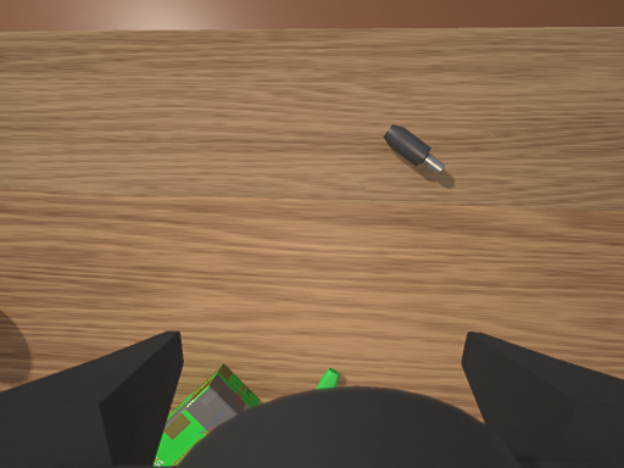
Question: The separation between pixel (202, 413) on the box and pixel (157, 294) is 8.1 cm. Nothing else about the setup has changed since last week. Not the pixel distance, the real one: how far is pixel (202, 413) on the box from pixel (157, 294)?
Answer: I get 8.1 cm.

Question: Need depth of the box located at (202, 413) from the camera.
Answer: 20.4 cm.

